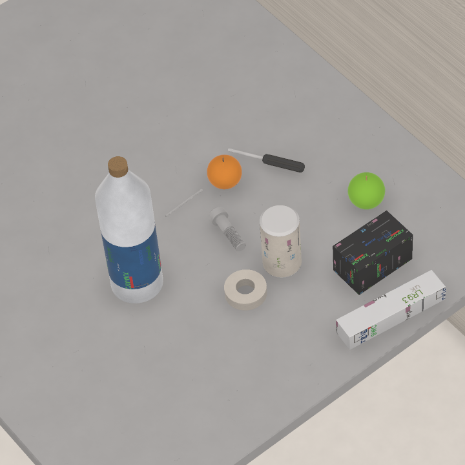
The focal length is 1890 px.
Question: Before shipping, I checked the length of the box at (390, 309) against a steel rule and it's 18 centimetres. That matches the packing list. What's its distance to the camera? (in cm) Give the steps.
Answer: True span ~ 18.0 cm (your figure)
Edge pixels: (339, 336), (441, 282)
Span in pixels = sqrt((441 - 339)**2 + (336 - 282)**2) = 115 px
Depth = focal length * true span / span in pixels = 1890 * 18.0 / 115 = 295.8 cm
